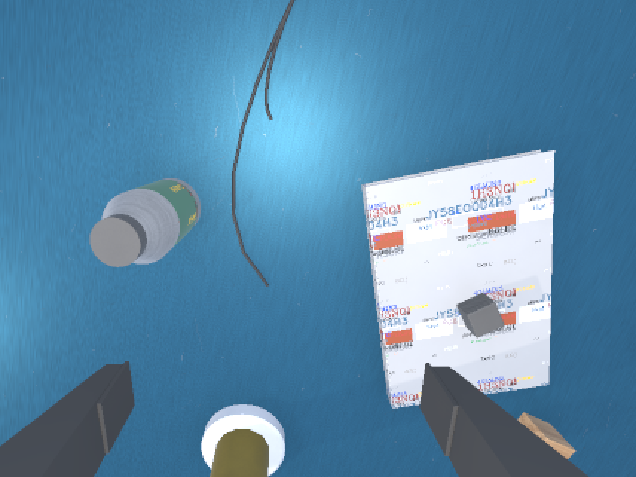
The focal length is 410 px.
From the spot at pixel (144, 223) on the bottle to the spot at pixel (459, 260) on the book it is 27 centimetres.
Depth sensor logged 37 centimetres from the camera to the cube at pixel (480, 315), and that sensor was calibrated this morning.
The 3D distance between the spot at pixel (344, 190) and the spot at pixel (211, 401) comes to 25.7 centimetres.
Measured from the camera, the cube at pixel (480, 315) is 37 centimetres away.
